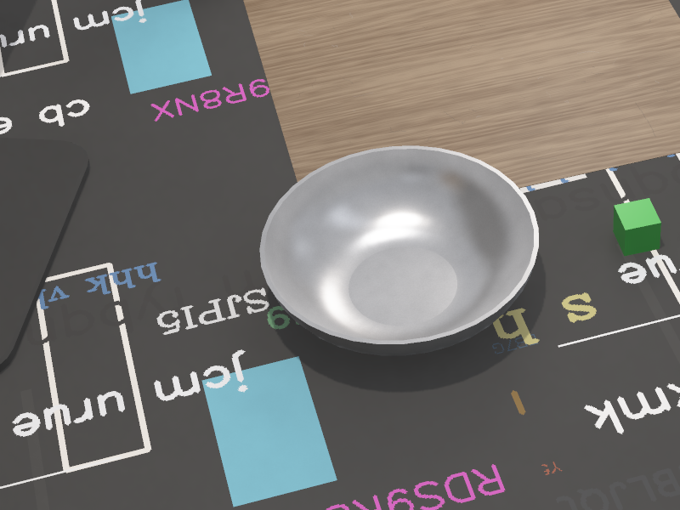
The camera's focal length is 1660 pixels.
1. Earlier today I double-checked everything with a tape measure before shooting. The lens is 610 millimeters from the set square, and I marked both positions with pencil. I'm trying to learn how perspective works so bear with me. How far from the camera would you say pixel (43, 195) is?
1138 millimeters
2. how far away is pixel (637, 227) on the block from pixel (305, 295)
213 millimeters
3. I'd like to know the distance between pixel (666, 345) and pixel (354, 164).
235 millimeters
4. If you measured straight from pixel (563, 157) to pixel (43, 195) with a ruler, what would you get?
357 millimeters
